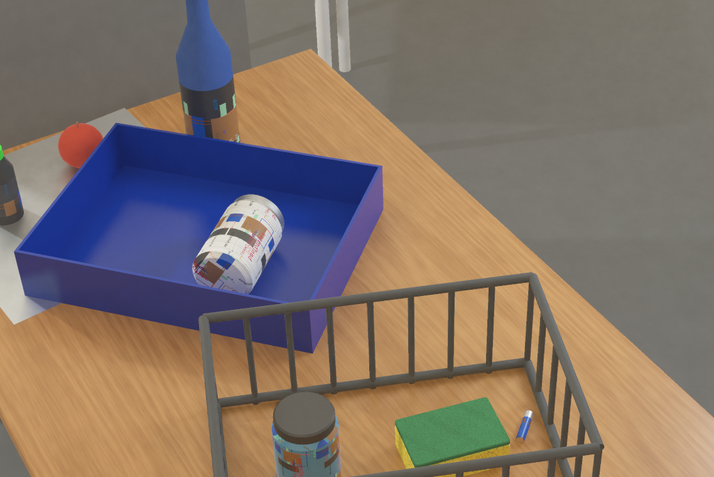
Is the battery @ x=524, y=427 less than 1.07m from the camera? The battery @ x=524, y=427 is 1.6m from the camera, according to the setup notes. no
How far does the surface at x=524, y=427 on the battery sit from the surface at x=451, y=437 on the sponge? 0.1m
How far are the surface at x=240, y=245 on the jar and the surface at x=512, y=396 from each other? 0.4m
